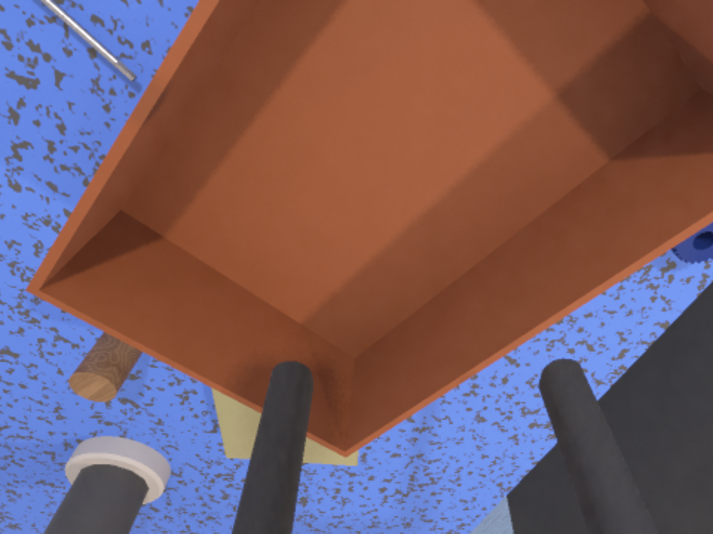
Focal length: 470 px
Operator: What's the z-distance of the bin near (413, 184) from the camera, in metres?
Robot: 0.27 meters
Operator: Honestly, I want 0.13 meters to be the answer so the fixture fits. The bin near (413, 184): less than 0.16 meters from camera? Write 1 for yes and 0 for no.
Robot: 0
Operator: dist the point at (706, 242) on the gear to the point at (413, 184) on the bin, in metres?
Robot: 0.18 meters
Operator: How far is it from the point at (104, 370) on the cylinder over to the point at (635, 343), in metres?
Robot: 0.37 meters
